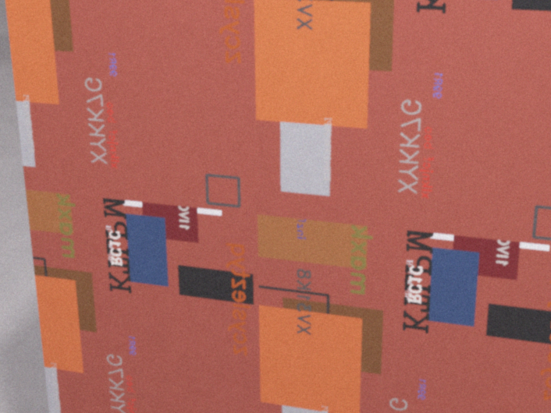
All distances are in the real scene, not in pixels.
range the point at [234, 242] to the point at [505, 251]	8.9 cm
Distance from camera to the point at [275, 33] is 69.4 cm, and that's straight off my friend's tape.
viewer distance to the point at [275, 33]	69.4 cm
